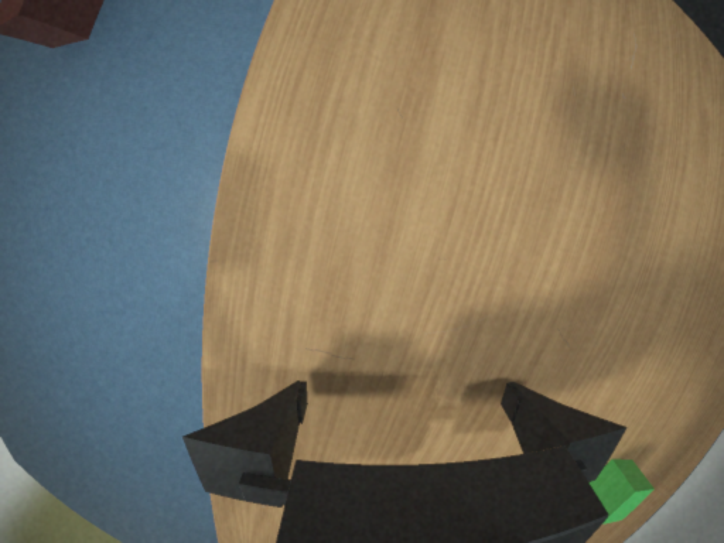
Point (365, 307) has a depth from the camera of 13 centimeters.
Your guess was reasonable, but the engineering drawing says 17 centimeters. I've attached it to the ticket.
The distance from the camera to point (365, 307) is 17 centimeters.
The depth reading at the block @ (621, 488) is 18 centimeters.
